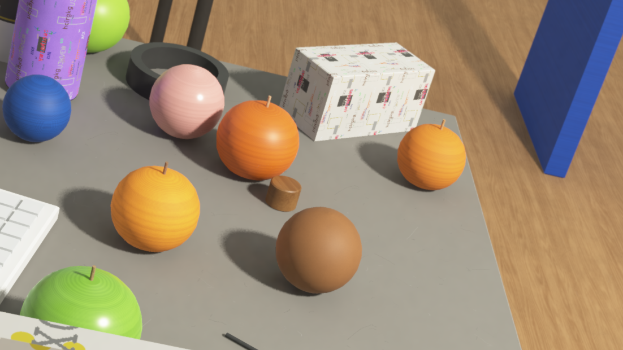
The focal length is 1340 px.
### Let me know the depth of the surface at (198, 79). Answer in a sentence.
It's about 118 cm away.

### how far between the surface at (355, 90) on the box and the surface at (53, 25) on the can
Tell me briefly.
Somewhere around 29 cm.

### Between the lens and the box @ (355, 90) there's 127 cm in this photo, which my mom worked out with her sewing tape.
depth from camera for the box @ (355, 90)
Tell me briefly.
127 cm.

